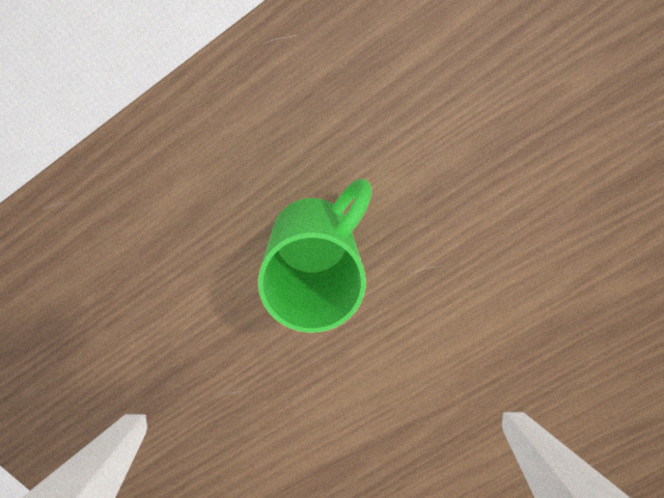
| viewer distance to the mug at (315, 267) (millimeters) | 402 |
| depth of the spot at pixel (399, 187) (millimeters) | 387 |
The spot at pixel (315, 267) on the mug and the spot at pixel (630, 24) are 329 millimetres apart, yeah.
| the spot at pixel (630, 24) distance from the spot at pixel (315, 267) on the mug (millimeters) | 329 |
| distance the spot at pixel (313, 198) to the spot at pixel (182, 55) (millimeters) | 769 |
